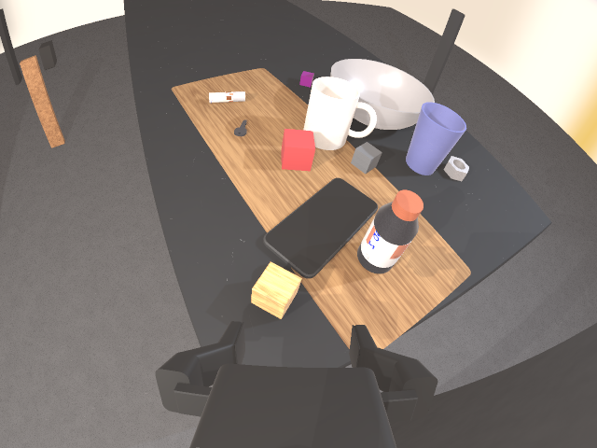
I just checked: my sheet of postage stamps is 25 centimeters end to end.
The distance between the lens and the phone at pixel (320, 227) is 38.7 centimeters.
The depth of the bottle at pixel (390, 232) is 31.2 centimeters.
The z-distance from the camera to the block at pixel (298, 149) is 42.4 centimeters.
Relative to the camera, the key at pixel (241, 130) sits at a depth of 48.8 centimeters.
